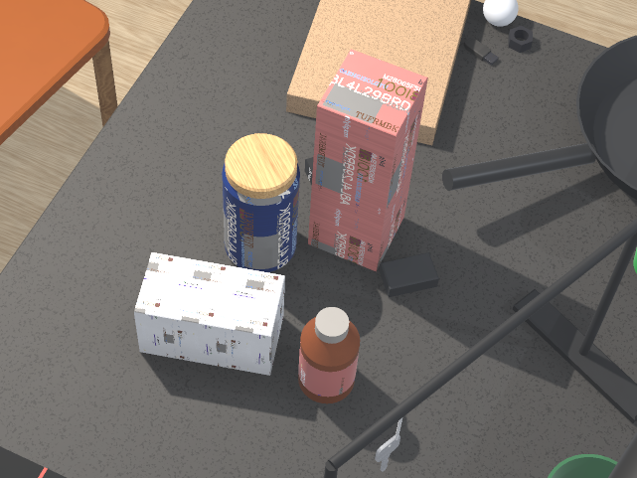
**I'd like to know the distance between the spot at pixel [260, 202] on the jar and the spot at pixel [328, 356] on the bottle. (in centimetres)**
15.6 centimetres

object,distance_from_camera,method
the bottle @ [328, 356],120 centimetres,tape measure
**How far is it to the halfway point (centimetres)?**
60 centimetres

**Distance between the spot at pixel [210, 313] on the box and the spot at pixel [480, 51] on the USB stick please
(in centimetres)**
49.3 centimetres

